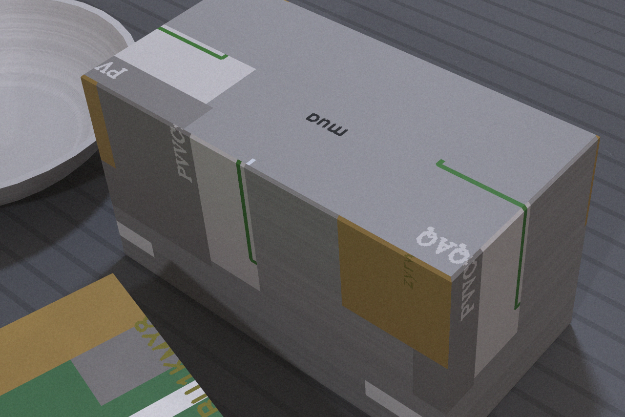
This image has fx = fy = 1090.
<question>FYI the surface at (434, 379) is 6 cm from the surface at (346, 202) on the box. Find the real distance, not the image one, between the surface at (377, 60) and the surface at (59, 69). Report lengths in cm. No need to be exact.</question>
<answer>20 cm</answer>
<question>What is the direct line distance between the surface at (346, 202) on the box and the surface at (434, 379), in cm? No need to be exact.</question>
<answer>It comes to 6 cm.</answer>
